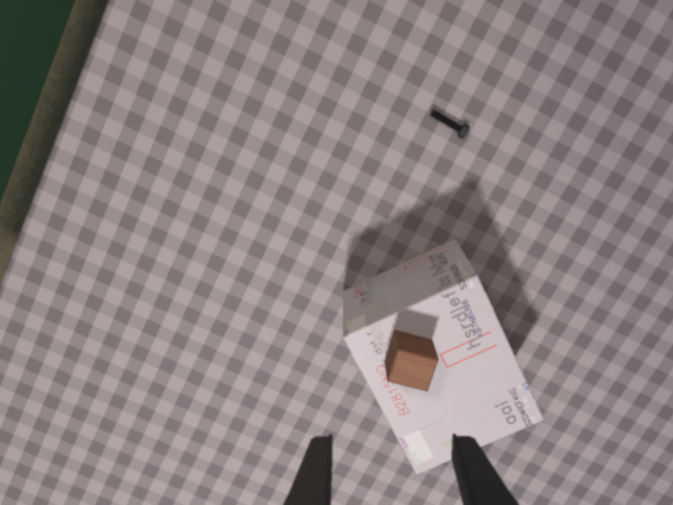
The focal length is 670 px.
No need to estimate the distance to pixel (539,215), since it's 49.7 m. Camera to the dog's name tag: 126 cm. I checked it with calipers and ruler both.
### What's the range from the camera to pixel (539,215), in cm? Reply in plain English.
It looks closer to 49.7 cm, so I'd double-check that 49.7 m.

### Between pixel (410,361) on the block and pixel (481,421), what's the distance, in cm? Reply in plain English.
~8.4 cm

